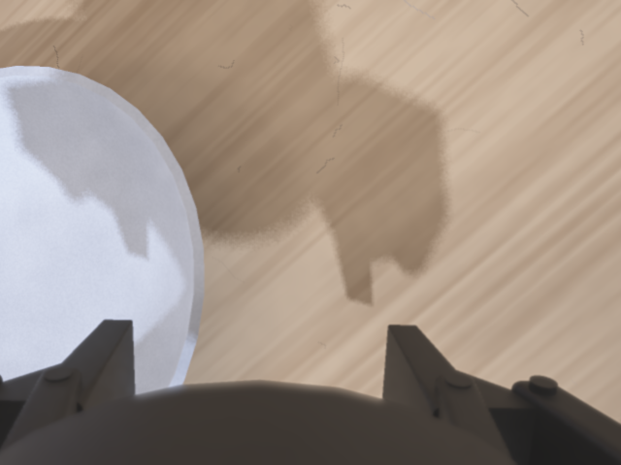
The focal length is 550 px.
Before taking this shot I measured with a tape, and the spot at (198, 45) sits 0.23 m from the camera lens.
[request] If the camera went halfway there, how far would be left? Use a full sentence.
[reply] That would be 0.115 m.
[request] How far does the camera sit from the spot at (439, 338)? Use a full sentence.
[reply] Along the camera's viewing axis, the spot at (439, 338) is 0.197 m out.
